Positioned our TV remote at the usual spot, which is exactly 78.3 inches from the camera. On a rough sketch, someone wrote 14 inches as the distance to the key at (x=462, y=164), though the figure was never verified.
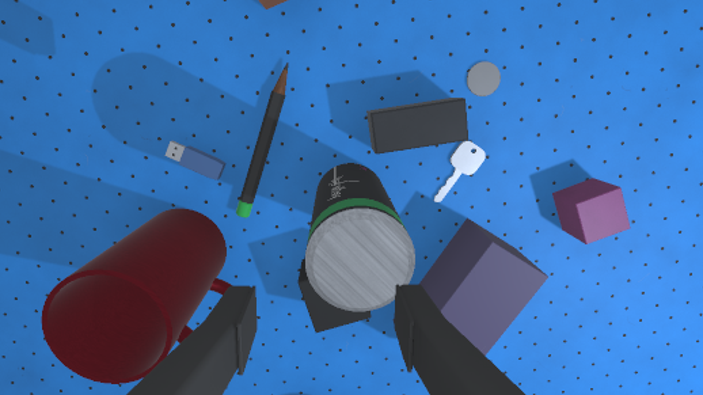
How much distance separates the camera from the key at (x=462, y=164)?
12.4 inches
